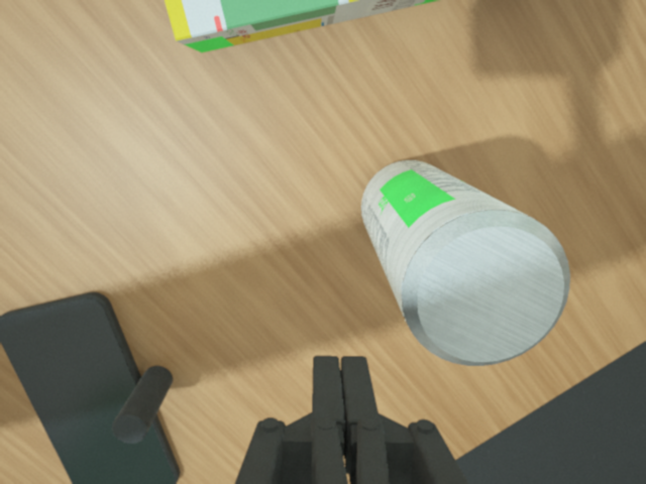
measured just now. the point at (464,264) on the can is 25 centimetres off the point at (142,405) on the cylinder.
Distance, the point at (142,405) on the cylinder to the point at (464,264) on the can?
25 centimetres
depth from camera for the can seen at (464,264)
approx. 16.3 centimetres
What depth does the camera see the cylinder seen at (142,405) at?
approx. 30.9 centimetres
